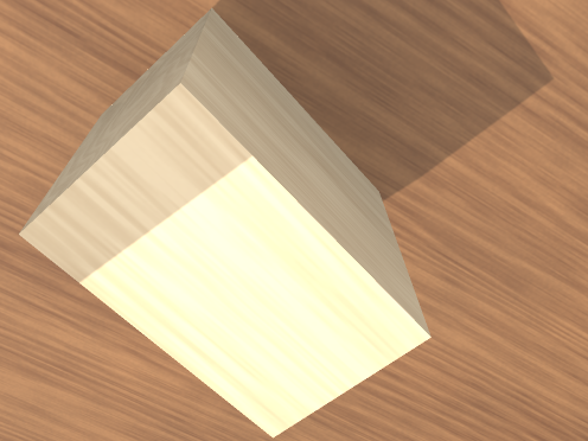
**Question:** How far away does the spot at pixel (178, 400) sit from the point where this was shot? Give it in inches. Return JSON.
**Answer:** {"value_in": 5.8}

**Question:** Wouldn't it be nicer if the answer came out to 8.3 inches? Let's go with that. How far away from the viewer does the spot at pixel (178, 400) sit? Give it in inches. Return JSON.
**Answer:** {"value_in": 5.8}

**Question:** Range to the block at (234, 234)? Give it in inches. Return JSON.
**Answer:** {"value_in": 3}

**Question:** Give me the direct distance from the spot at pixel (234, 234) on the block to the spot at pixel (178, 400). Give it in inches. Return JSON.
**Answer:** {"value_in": 3.3}

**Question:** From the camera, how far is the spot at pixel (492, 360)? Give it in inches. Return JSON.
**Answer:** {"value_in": 5.7}

